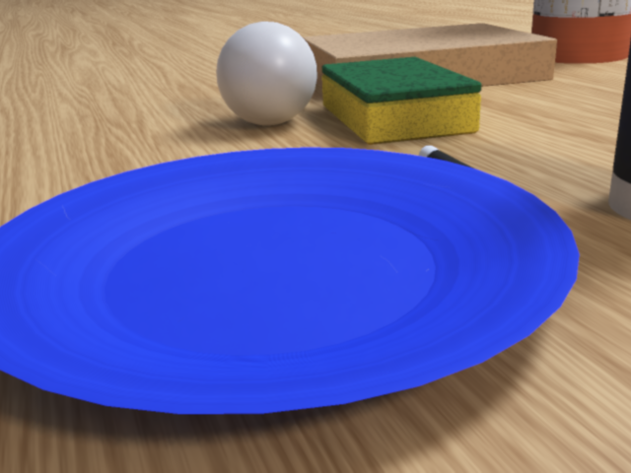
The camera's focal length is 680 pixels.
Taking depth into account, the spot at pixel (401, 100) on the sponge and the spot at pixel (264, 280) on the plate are 20 centimetres apart.
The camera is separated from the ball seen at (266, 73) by 42 centimetres.
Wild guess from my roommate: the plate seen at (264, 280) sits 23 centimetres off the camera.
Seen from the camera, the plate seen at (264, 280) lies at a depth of 24 centimetres.
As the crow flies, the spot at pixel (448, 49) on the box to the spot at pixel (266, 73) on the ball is 18 centimetres.
